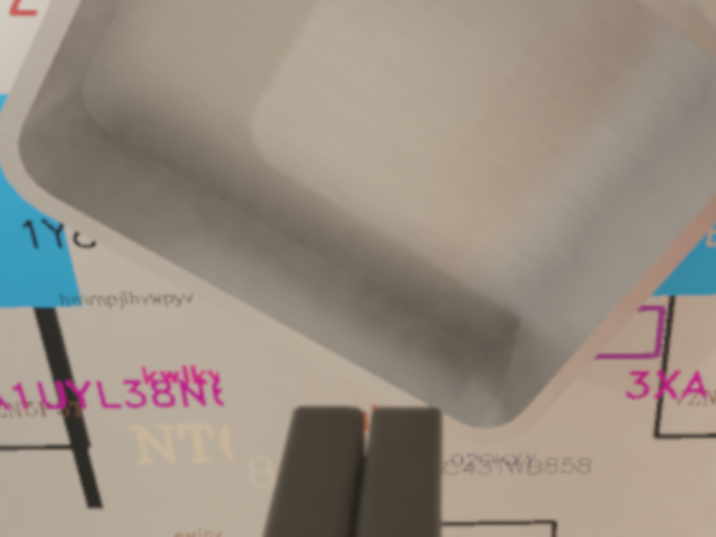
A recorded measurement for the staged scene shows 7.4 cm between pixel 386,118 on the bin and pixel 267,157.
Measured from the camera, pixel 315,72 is 53.6 cm away.
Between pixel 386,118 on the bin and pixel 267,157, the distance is 7.4 cm.
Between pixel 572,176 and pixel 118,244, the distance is 25.7 cm.
